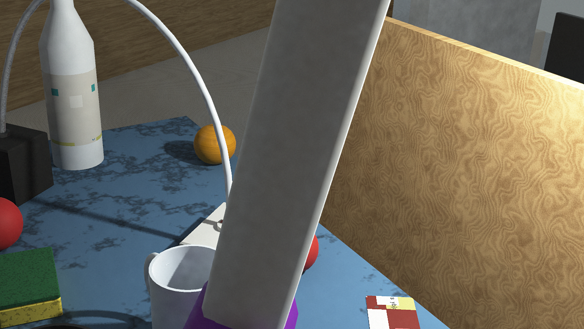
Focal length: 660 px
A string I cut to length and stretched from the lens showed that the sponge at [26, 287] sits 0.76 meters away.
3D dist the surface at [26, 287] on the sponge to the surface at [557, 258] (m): 0.697
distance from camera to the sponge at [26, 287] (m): 0.76
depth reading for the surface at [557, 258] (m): 0.927
